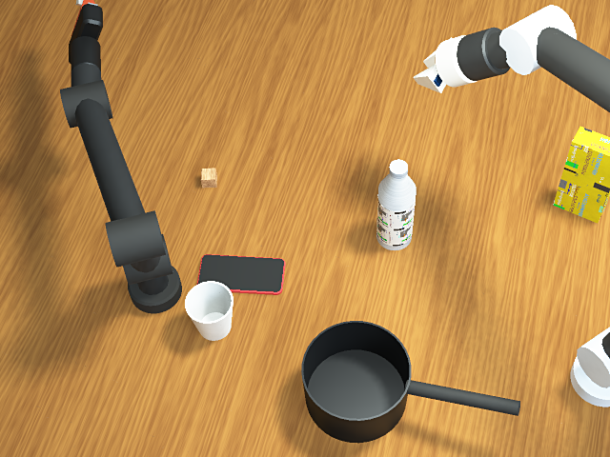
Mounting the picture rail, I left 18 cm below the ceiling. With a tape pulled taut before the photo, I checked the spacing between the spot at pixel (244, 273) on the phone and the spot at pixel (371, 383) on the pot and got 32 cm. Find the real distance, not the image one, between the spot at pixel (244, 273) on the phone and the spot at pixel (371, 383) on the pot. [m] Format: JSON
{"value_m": 0.32}
